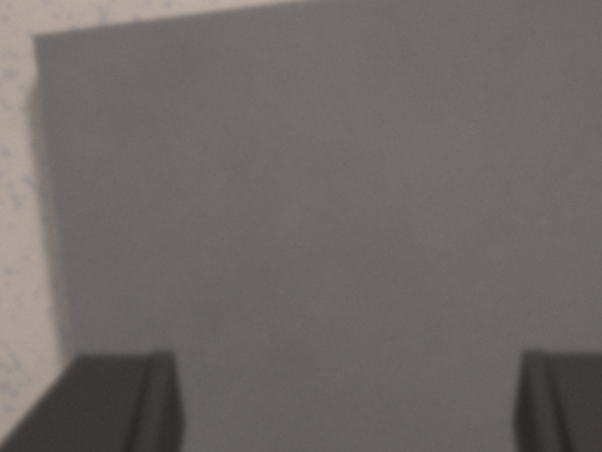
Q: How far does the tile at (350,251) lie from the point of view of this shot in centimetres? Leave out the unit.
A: 11.4
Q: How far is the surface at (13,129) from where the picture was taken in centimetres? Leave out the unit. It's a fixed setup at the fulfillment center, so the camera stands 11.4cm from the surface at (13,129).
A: 11.4
